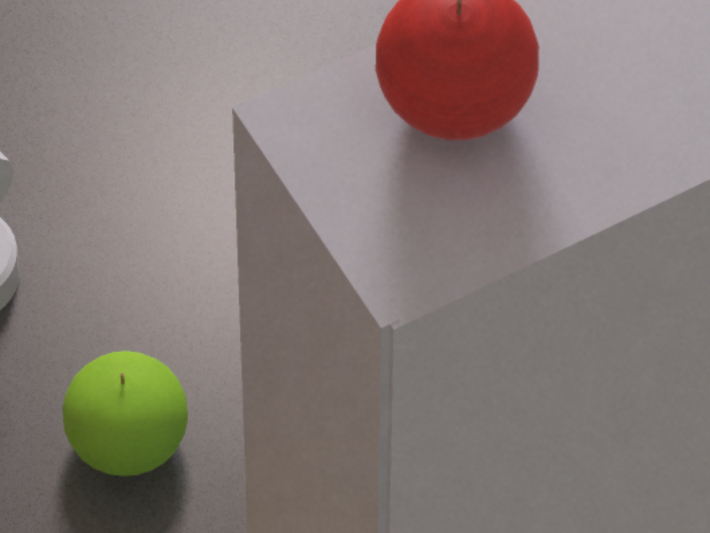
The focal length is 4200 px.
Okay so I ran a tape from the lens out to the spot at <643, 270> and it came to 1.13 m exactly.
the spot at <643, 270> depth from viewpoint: 1.13 m.
